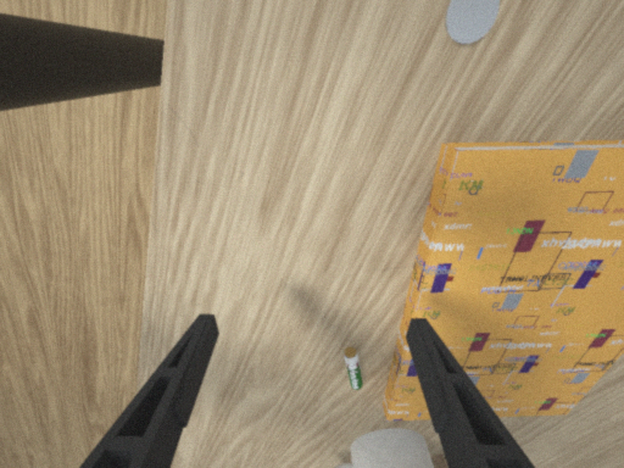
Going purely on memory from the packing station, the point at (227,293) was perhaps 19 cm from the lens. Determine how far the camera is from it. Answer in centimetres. 18.5 cm.
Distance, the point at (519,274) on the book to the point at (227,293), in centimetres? 18.1 cm.
